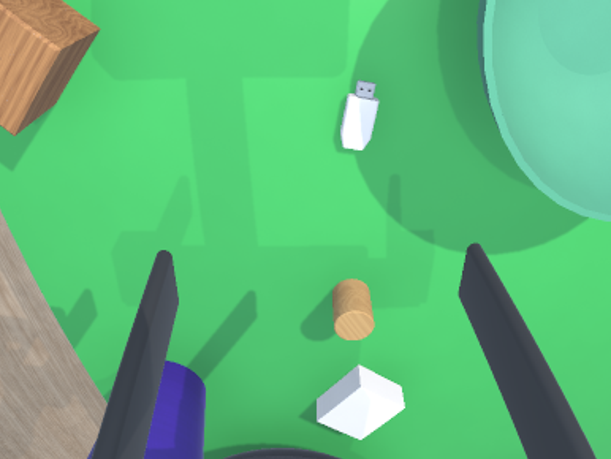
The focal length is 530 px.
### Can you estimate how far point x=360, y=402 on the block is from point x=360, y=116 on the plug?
~17.5cm

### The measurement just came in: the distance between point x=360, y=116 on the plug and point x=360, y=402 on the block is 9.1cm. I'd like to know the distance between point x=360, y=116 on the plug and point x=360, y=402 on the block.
9.1cm

